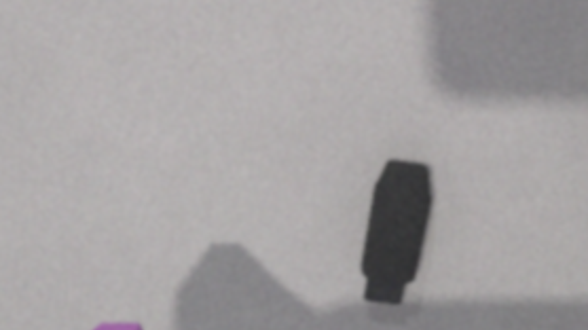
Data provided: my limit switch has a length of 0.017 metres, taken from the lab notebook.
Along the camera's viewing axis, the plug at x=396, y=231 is 0.15 metres out.
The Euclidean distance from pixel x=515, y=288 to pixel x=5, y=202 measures 0.11 metres.
